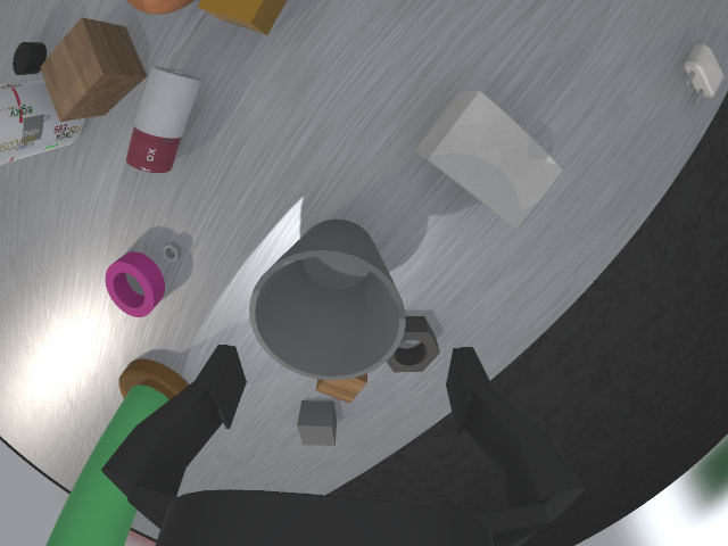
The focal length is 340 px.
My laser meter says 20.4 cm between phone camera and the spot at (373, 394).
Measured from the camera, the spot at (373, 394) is 20.4 cm away.
